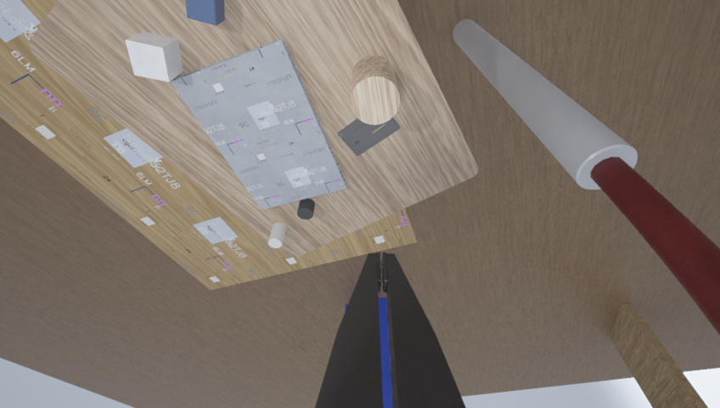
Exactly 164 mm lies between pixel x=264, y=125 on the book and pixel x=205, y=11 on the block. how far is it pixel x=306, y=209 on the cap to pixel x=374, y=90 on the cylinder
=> 285 mm
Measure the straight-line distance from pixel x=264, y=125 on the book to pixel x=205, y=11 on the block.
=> It's 164 mm.
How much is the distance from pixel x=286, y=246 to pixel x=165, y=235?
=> It comes to 267 mm.
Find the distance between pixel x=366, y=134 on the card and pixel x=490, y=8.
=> I get 1090 mm.
